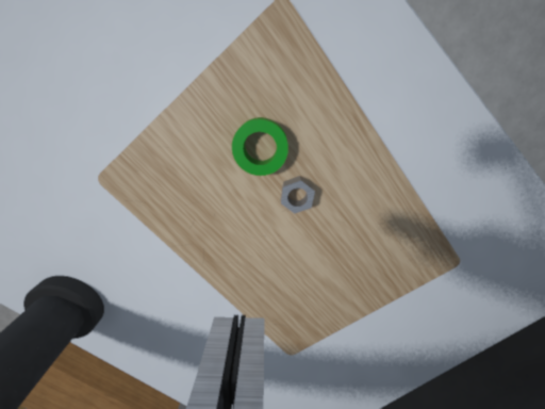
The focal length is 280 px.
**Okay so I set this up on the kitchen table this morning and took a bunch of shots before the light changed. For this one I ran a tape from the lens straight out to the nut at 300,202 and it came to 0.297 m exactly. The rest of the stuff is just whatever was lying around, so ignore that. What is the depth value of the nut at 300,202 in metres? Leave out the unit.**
0.297

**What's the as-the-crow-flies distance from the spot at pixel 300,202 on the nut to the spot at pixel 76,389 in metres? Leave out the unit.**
1.801

